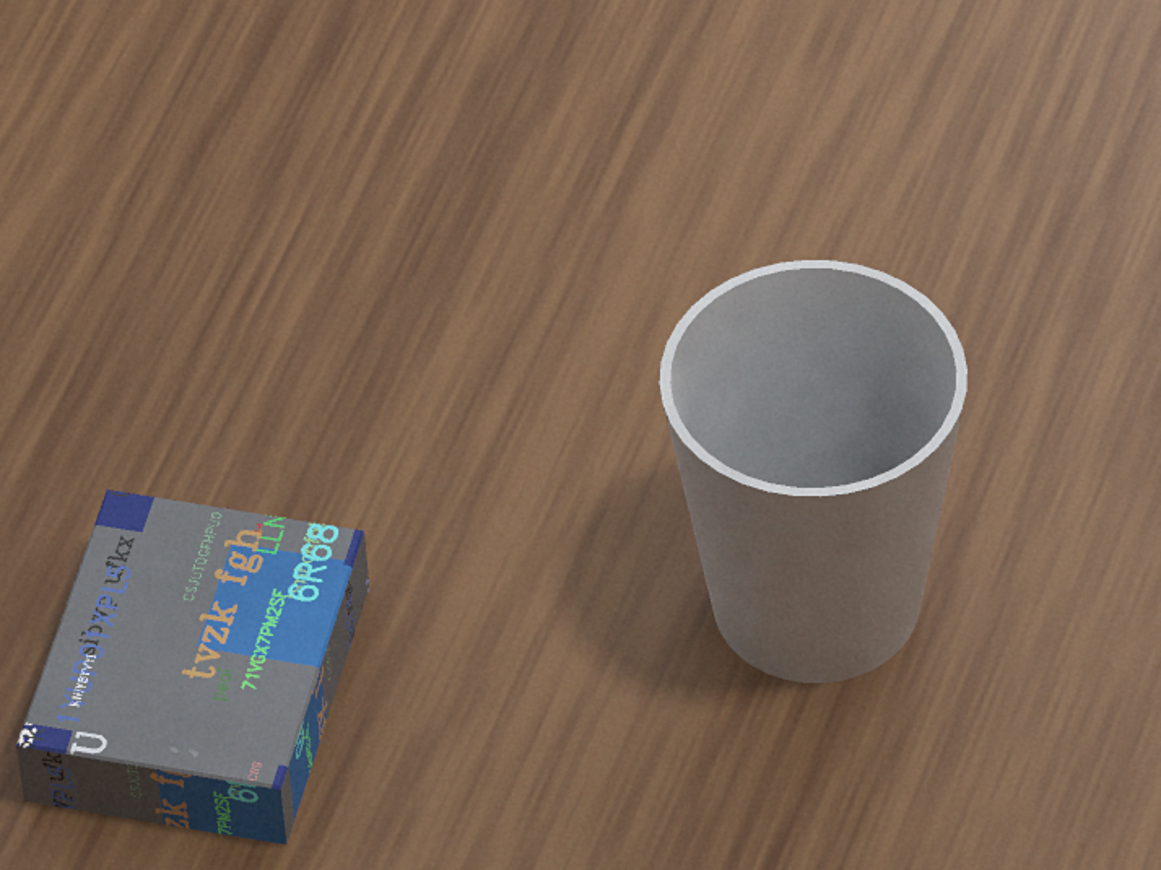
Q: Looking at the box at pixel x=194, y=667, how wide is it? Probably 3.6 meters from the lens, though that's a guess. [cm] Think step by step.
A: Depth ≈ 208.0 cm
Edges: (53, 642), (335, 689)
Size in the image = √((335 - 53)² + (689 - 642)²) = 286 px
Focal length ≈ 7280 px
True size = depth · size in the image / focal length = 208.0 · 286 / 7280 = 8.2 cm
